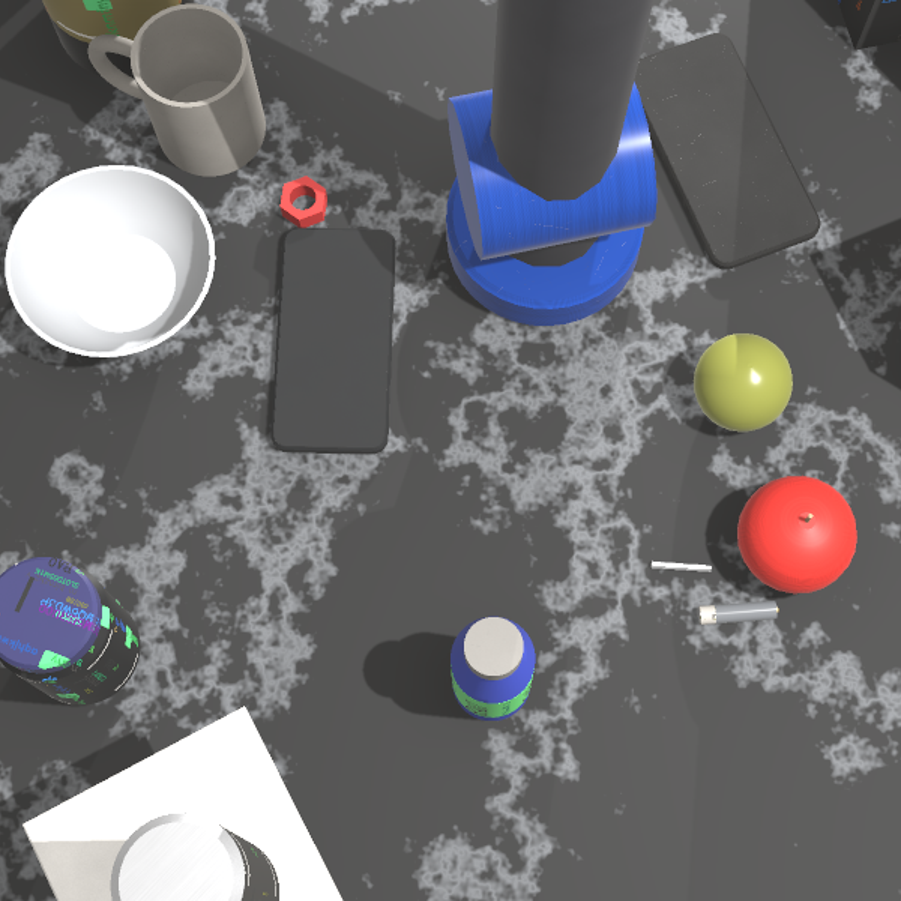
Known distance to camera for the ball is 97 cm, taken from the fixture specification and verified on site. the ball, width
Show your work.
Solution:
Depth = 97.0 cm, as given
Endpoints: (694, 382), (792, 382)
Size in the image = 792 - 694 = 98 px
Focal length: about 1680 px
Physical size = depth * size in the image / focal length = 97.0 * 98 / 1680 = 5.7 cm
